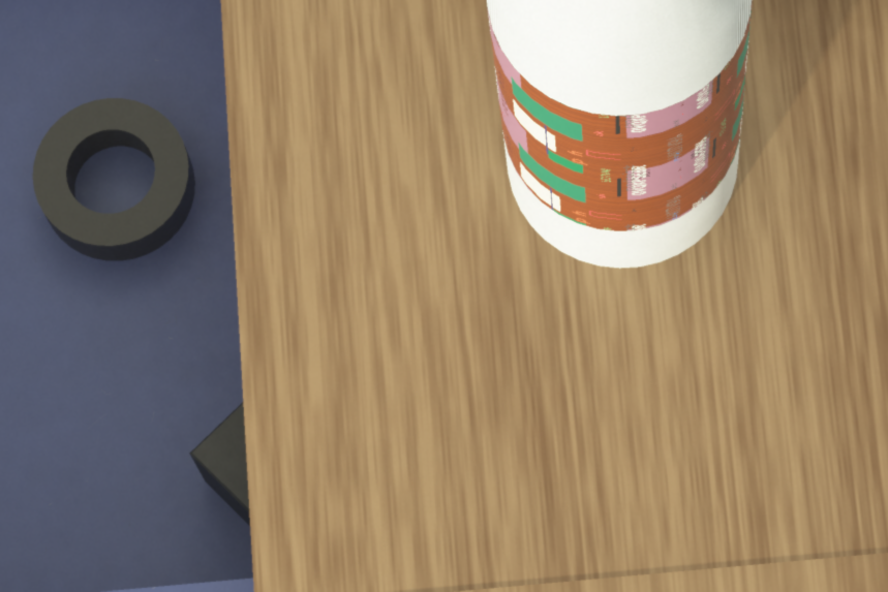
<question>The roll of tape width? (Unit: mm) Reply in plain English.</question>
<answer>Somewhere near 56 mm.</answer>
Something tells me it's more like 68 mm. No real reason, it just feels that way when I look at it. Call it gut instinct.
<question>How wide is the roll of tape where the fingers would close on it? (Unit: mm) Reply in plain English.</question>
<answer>Maybe 56 mm.</answer>
